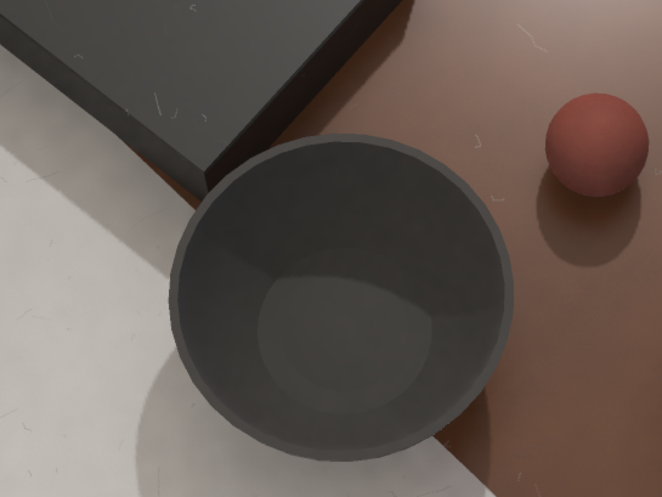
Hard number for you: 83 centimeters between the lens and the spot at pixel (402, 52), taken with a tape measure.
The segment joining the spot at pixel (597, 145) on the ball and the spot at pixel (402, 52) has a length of 8.9 centimeters.
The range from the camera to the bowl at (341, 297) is 79.5 centimeters.
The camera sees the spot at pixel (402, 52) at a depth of 83 centimeters.
